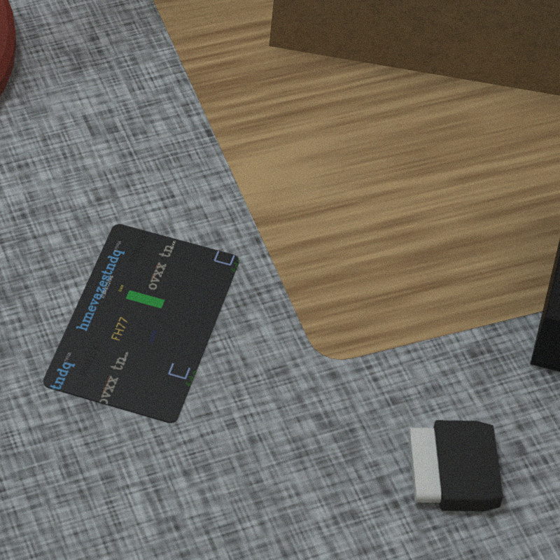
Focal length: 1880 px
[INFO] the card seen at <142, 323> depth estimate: 28.9 inches
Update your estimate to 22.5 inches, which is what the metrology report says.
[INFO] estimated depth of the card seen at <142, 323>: 22.5 inches
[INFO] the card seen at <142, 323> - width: 1.7 inches
